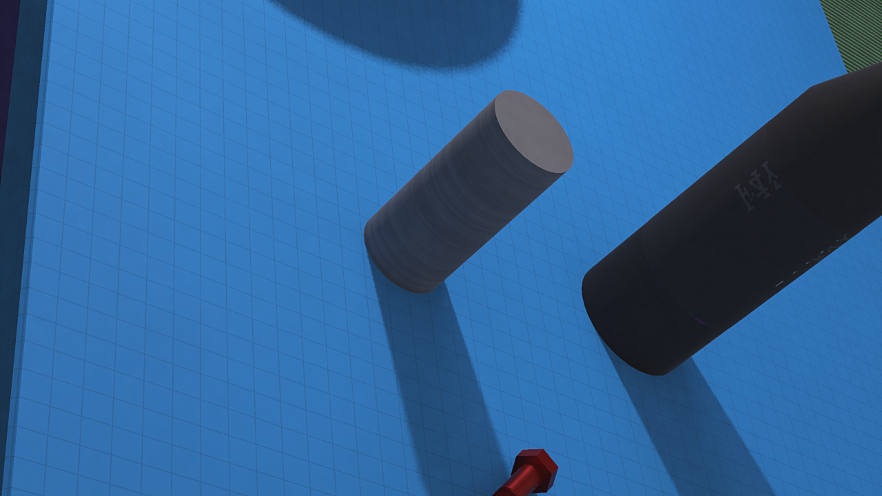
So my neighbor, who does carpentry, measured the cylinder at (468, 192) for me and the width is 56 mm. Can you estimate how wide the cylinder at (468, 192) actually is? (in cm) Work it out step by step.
Physical size = 5.6 cm, as given
There's nothing to calculate: the width is 5.6 cm.
